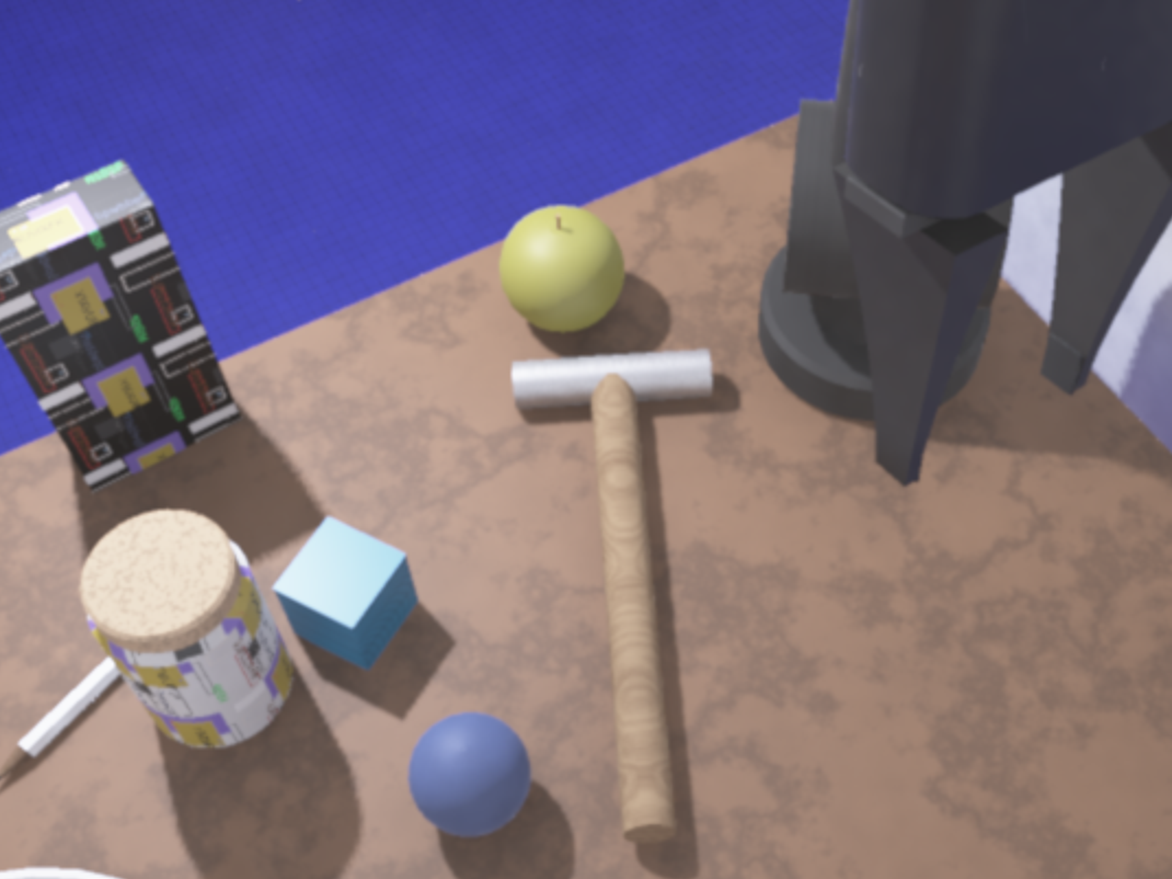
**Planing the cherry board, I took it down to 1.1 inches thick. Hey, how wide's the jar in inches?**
2.7 inches

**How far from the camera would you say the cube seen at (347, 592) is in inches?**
27.4 inches

